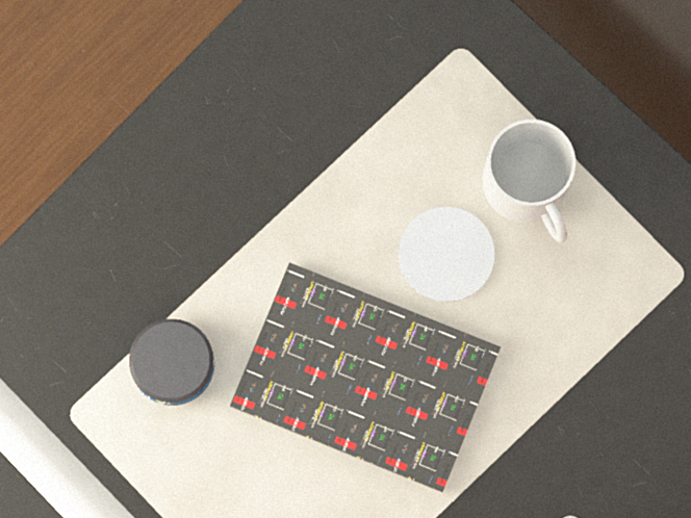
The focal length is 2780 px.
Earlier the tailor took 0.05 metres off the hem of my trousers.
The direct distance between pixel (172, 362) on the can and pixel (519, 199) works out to 0.4 metres.
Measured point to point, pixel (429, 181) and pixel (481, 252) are 0.1 metres apart.
